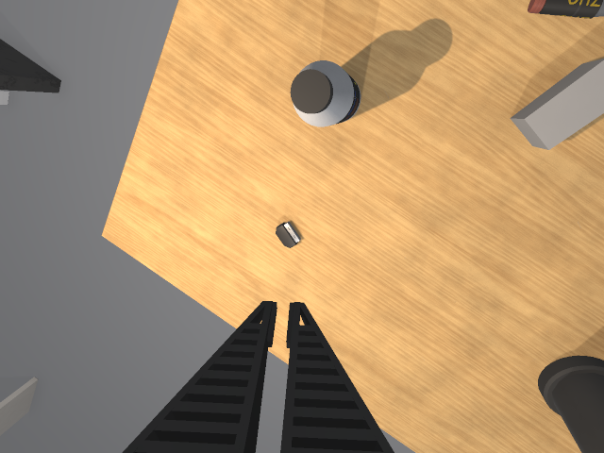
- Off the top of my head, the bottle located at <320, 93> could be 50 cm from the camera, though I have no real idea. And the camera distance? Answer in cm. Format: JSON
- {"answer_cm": 22.6}
